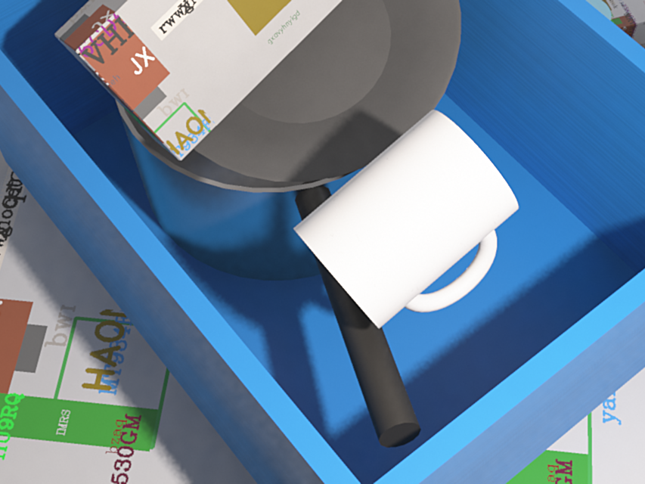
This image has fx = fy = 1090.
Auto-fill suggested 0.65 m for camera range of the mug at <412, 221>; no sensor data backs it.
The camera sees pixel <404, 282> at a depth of 0.525 m.
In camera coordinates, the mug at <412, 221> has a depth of 0.517 m.
